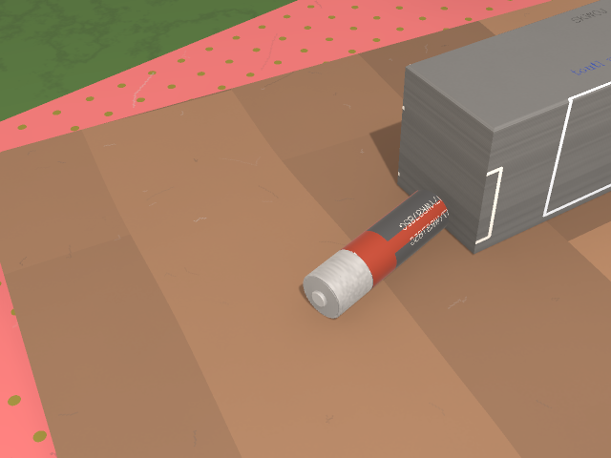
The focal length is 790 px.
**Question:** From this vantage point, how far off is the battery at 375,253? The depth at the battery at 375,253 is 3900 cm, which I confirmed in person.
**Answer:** It looks closer to 22.2 cm, so I'd double-check that 3900 cm.

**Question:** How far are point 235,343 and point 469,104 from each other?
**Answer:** 9.2 cm.

